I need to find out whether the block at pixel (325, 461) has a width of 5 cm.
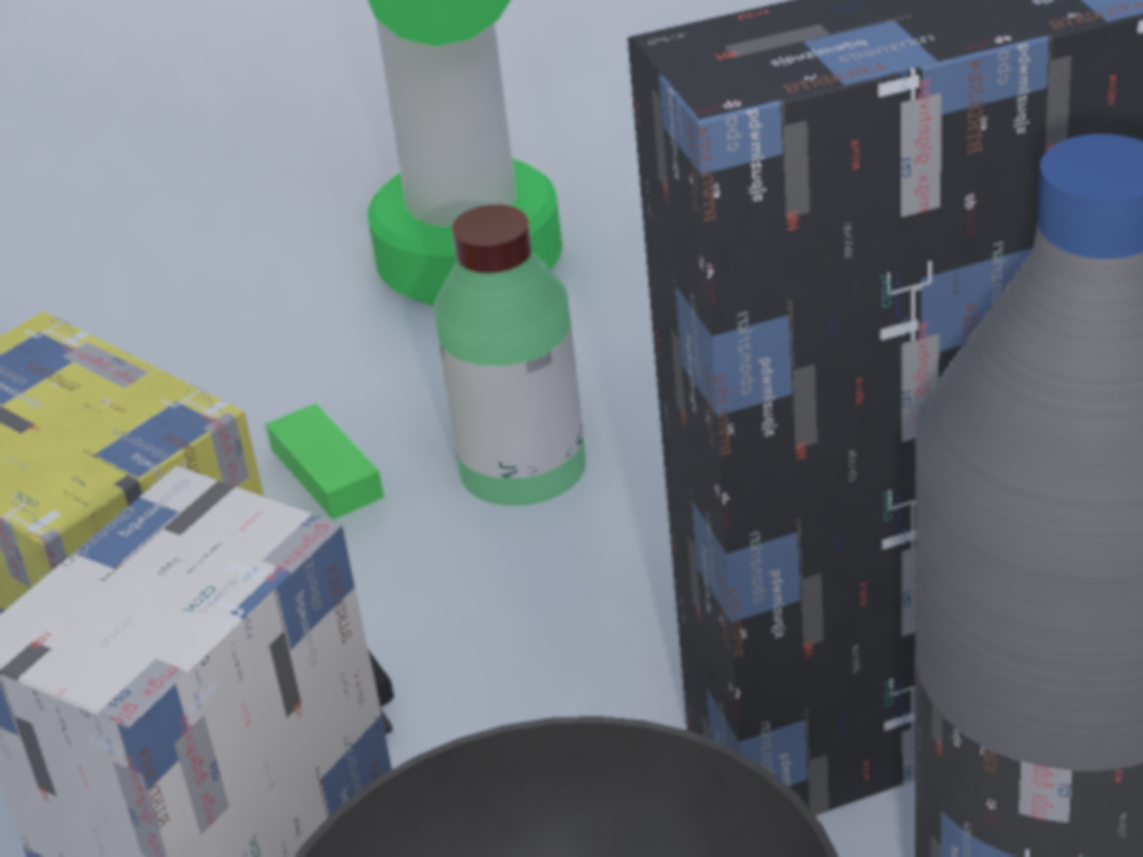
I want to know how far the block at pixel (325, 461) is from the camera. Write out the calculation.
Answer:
Physical size ≈ 2.7 cm
Edges: (301, 481), (349, 439)
Apparent size = √((349 - 301)² + (481 - 439)²) = 64 px
Focal length ≈ 2180 px
Depth = focal length · physical size / apparent size = 2180 · 2.7 / 64 = 92.0 cm
